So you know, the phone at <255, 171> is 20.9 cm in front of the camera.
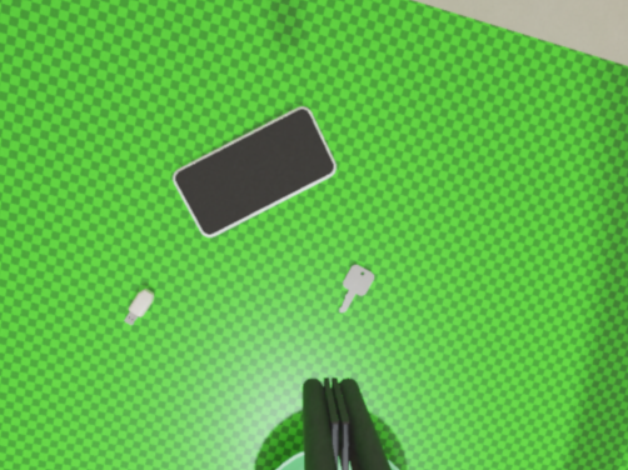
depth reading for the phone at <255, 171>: 20.9 cm
